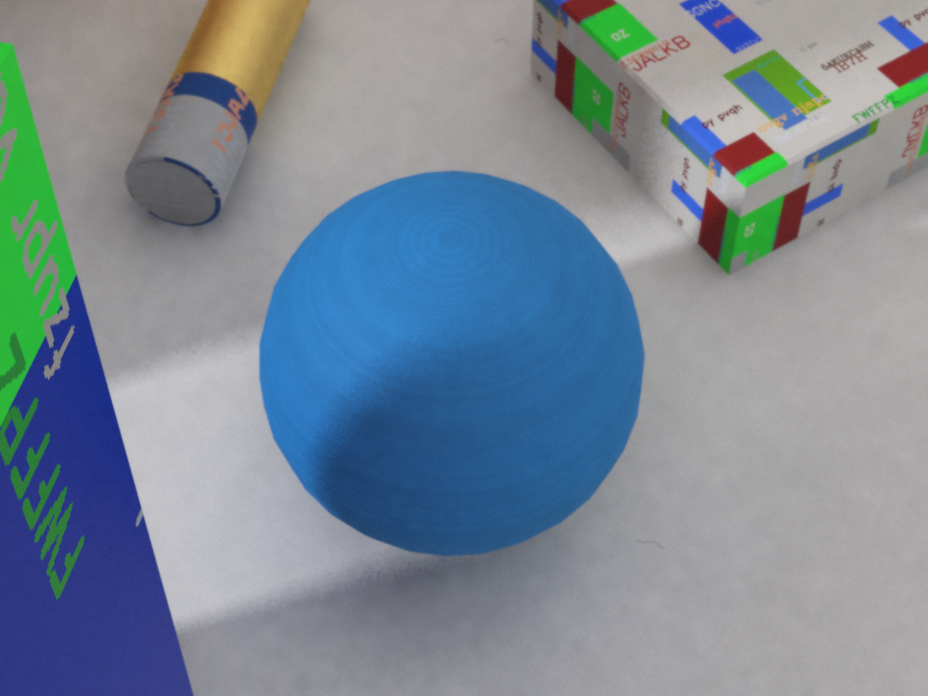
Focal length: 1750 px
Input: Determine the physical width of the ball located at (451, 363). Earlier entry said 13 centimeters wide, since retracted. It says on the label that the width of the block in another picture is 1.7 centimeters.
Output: 6 centimeters.
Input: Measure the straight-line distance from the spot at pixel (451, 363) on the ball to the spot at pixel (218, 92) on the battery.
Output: 12 centimeters.
